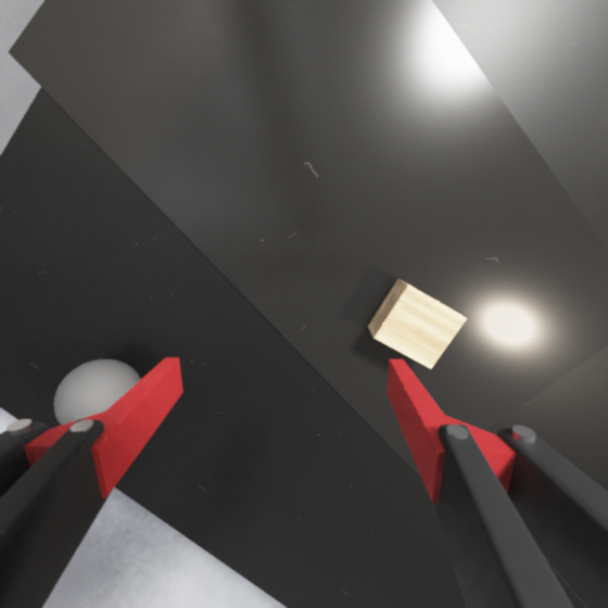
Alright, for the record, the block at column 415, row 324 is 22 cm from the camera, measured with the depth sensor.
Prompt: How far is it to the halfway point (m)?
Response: 0.11 metres

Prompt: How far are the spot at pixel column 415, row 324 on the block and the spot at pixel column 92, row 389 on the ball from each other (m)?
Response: 0.221 metres

